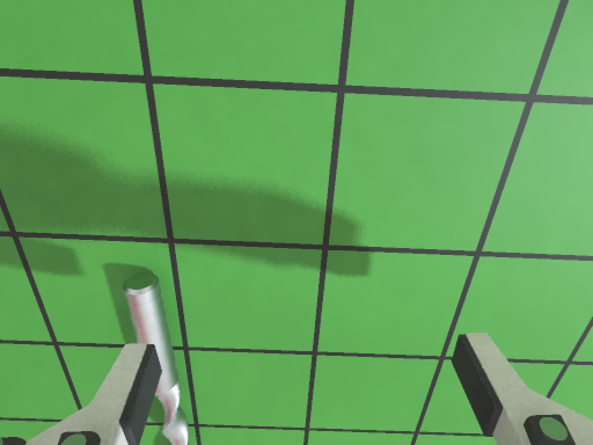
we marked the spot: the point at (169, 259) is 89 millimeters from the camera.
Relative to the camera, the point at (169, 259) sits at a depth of 89 millimeters.
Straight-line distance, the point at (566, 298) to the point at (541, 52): 59 millimeters.
